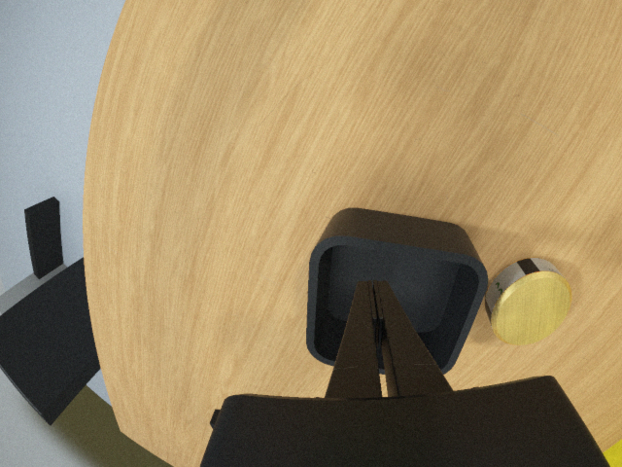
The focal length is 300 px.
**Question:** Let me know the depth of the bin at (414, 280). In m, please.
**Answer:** 0.263 m

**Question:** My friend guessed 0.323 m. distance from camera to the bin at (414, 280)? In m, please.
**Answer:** 0.263 m

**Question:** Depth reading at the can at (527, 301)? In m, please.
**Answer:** 0.208 m

